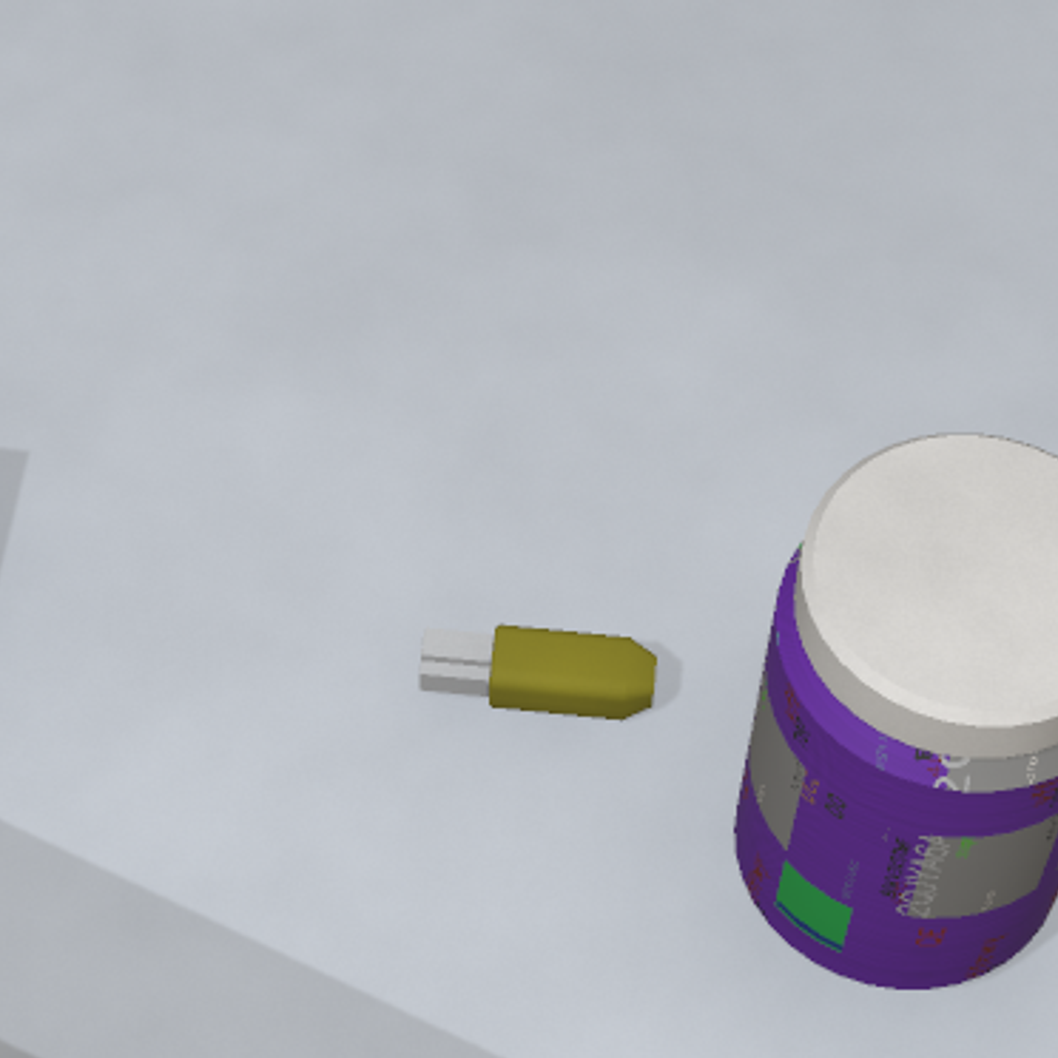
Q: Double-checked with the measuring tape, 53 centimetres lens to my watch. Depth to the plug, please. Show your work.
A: Physical span ≈ 1.7 cm
Endpoints: (533, 708), (541, 629)
Span in the image = √((541 − 533)² + (708 − 629)²) = 79 px
Focal length ≈ 2960 px
Depth = focal length × physical span / span in the image = 2960 × 1.7 / 79 = 63.7 cm
